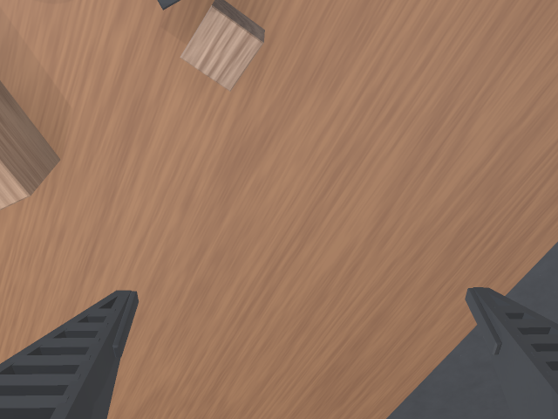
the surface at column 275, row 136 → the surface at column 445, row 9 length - 13.3 cm.
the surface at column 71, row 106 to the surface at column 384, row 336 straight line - 32 cm.
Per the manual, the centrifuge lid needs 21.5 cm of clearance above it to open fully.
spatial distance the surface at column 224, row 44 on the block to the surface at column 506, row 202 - 24 cm.
